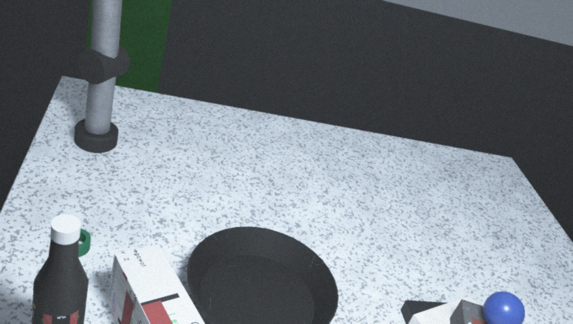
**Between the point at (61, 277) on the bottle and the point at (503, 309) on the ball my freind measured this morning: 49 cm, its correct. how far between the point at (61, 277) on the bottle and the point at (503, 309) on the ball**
49 cm

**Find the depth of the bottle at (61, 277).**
Approx. 54.7 cm

